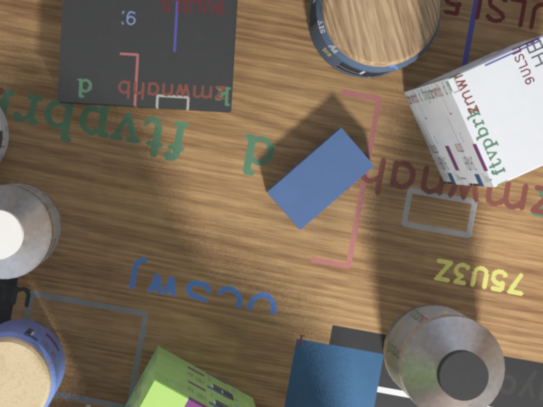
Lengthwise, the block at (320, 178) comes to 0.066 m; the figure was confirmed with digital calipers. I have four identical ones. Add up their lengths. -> 0.264 m
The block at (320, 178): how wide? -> 0.035 m
